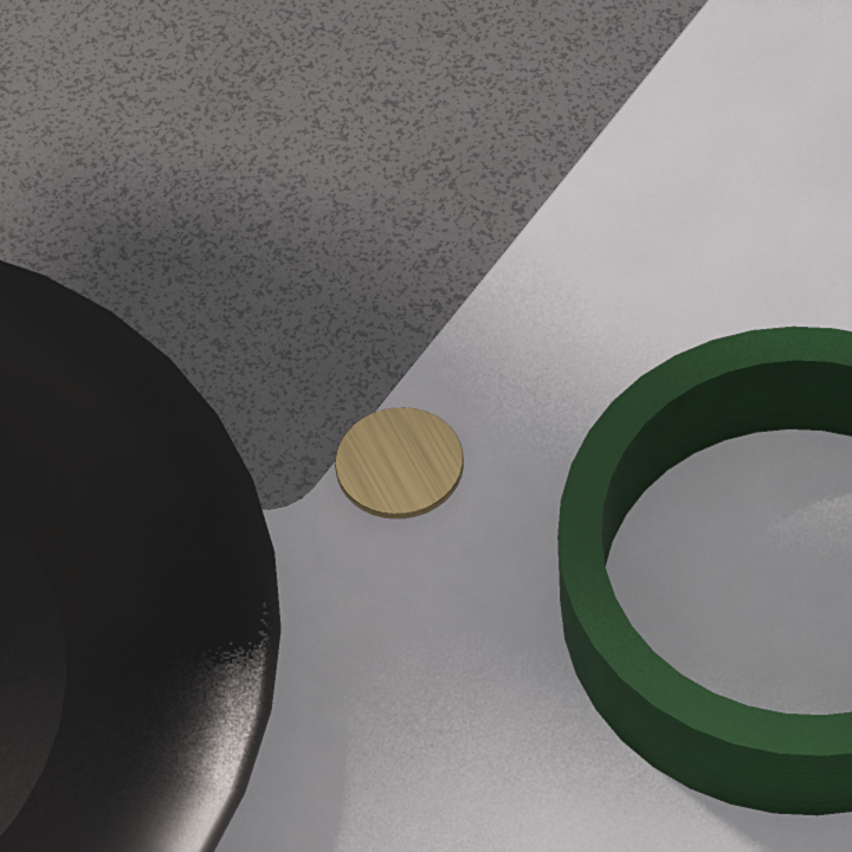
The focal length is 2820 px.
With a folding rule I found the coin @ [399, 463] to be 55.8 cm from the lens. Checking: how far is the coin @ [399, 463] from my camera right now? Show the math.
Depth ~ 55.8 cm (given)
No estimate is needed, so the answer is 55.8 cm.
